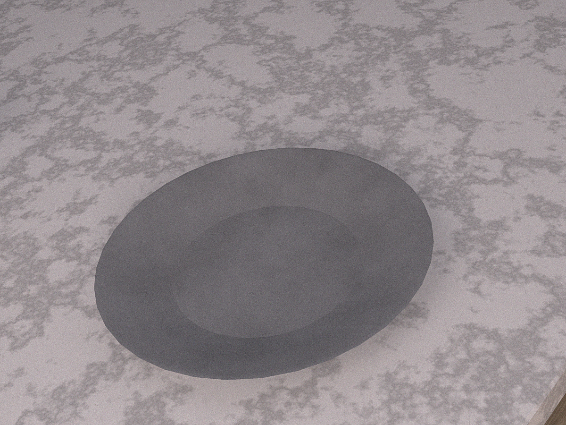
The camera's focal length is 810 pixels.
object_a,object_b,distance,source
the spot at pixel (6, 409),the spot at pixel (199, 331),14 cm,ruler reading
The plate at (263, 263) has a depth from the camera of 61.5 cm.
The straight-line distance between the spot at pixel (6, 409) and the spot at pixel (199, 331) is 14 cm.
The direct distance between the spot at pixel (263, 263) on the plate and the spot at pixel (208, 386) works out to 11.6 cm.
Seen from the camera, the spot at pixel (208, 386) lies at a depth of 53.5 cm.
